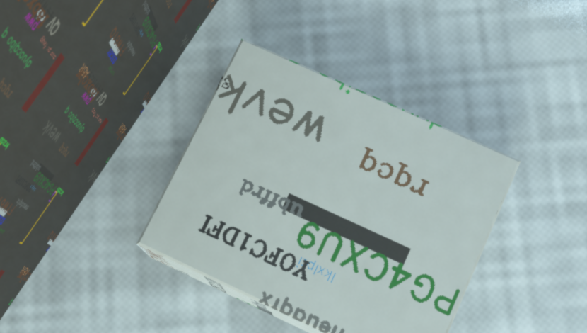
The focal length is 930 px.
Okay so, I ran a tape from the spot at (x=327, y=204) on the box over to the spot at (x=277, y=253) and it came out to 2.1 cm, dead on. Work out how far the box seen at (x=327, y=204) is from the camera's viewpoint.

27.9 cm

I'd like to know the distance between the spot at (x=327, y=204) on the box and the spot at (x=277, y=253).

2.1 cm

